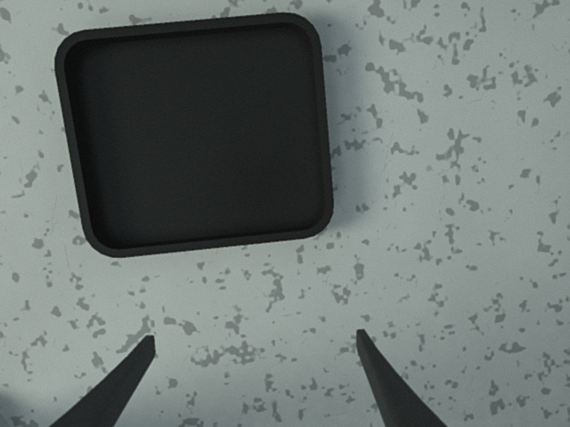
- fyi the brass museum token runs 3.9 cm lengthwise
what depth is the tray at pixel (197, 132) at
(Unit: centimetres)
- 28.4 cm
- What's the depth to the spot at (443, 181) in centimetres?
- 30 cm
